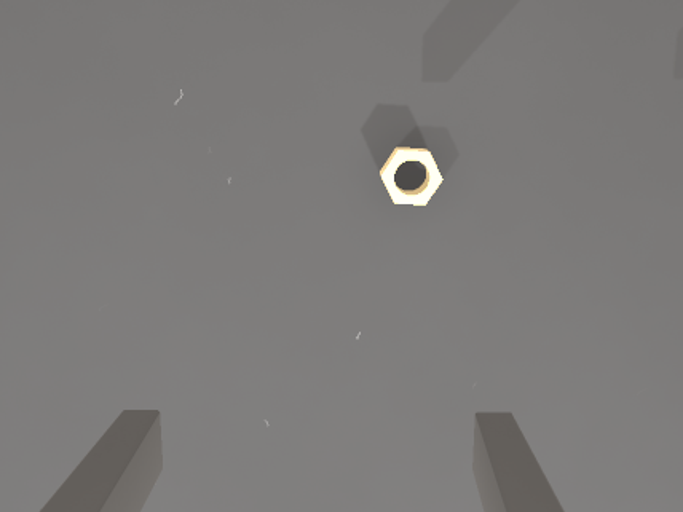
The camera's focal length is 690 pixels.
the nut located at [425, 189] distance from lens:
25 cm
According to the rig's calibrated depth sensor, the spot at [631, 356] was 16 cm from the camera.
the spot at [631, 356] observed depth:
16 cm
